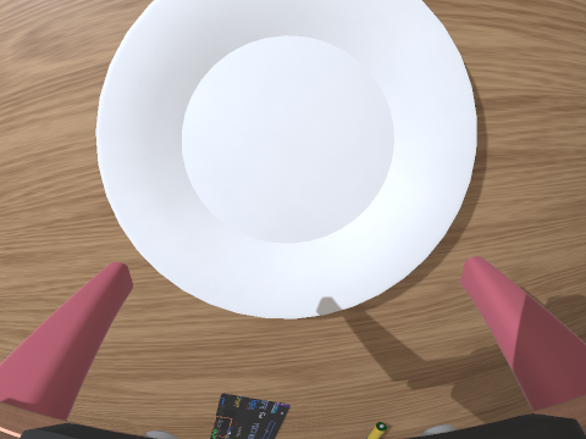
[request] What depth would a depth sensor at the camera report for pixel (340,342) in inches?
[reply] About 9.1 inches.
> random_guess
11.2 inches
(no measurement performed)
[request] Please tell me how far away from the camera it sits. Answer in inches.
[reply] About 9.1 inches.
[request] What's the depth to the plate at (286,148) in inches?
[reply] About 6.9 inches.
